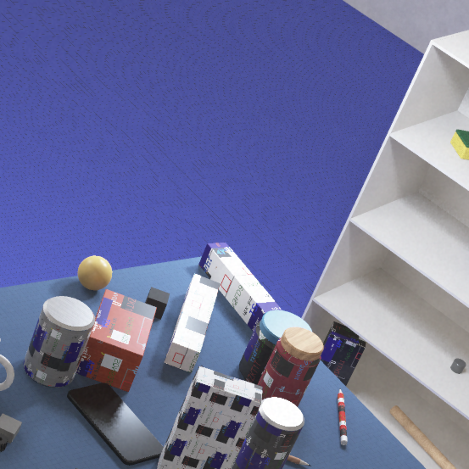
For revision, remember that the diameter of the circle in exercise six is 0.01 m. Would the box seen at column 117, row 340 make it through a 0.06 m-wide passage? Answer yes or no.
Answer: No
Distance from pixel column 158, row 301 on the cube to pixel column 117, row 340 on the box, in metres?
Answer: About 0.2 m
